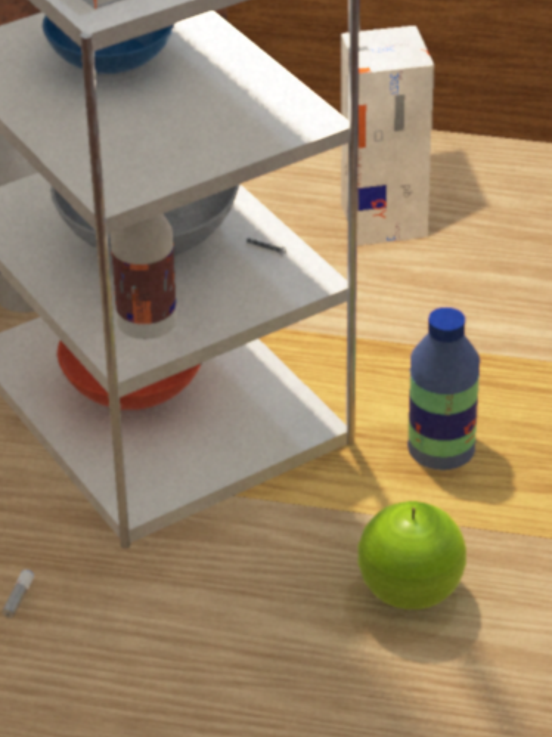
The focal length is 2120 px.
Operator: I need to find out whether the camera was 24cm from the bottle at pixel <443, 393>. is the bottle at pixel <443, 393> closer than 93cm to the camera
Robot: no
